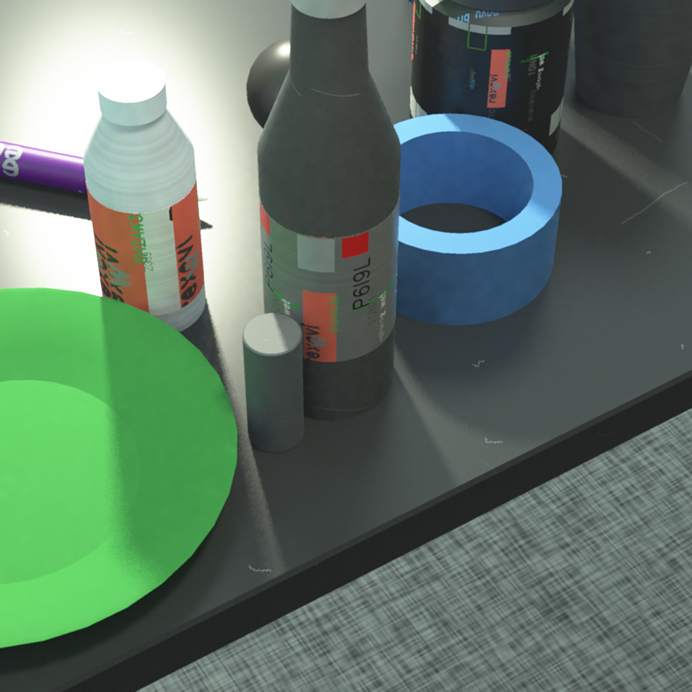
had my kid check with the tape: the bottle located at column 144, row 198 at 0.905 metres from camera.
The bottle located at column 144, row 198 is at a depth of 0.905 metres.
